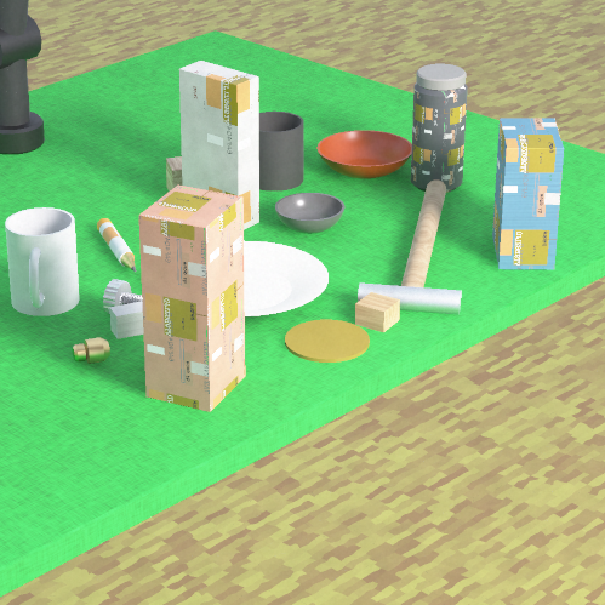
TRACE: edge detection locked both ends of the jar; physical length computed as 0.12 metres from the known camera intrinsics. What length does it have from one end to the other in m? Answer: 0.12
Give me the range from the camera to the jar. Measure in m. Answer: 1.92
